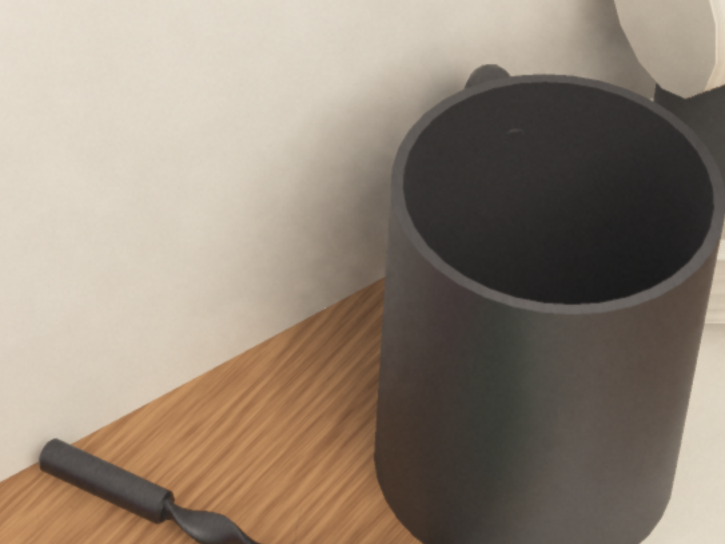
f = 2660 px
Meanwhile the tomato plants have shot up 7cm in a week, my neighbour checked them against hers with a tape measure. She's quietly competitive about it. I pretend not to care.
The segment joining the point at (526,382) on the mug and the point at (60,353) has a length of 13cm.
